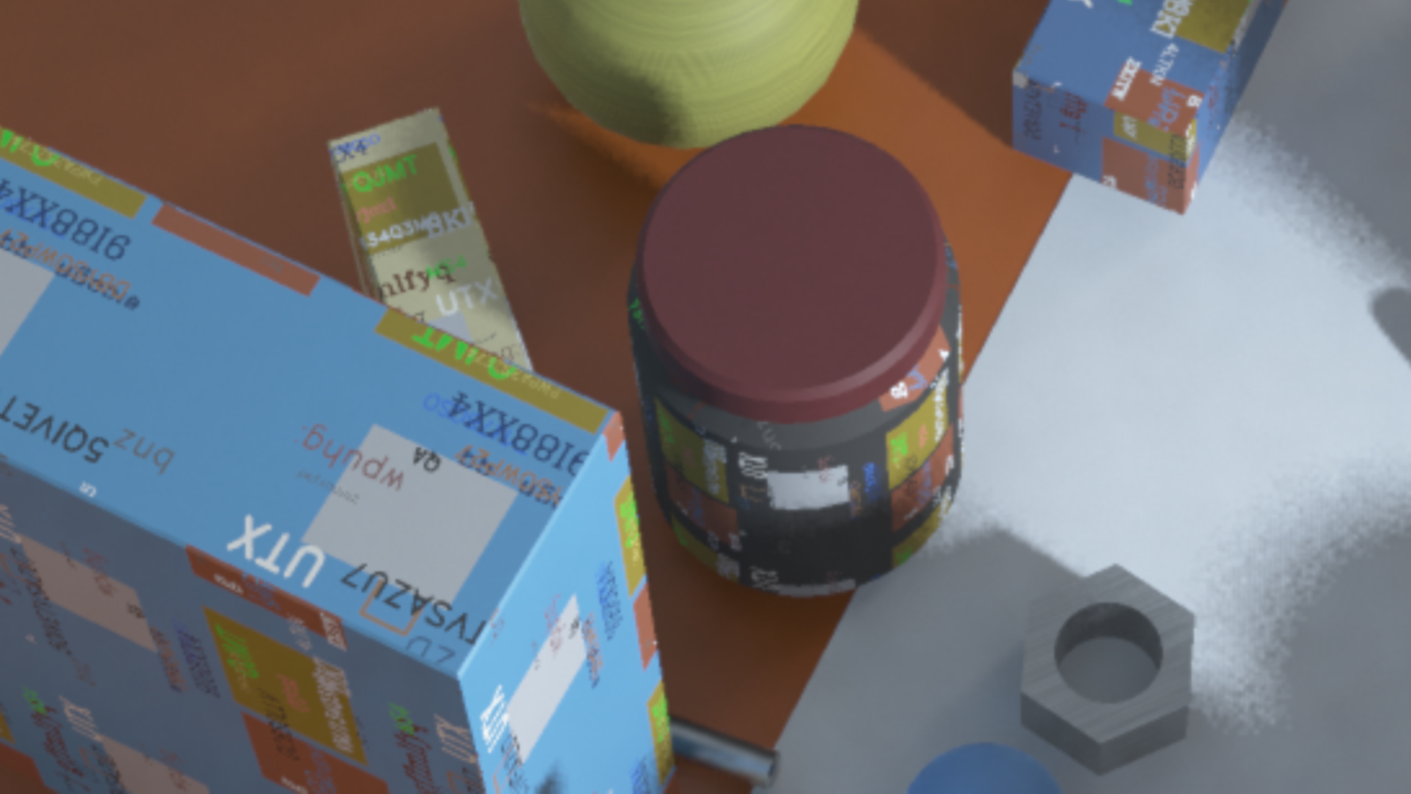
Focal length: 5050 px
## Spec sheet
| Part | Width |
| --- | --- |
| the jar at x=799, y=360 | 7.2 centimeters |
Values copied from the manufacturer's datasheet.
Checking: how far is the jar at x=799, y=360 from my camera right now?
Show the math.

Actual size = 7.2 cm (as stated)
Edge pixels: (635, 364), (960, 356)
Size in pixels = √((960 - 635)² + (364 - 356)²) = 325 px
Depth = focal length · actual size / size in pixels = 5050 · 7.2 / 325 = 111.9 cm
